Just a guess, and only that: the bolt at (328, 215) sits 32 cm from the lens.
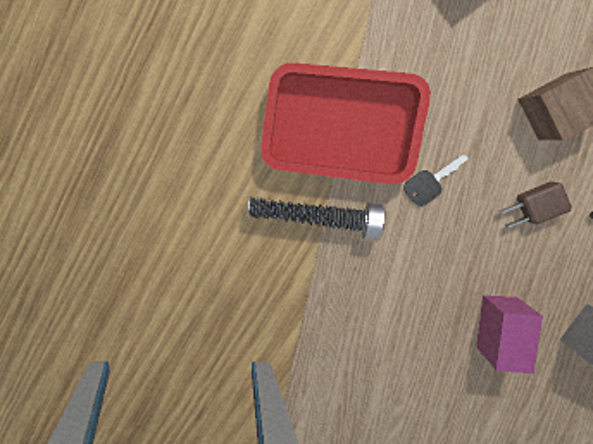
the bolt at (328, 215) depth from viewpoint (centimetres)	39
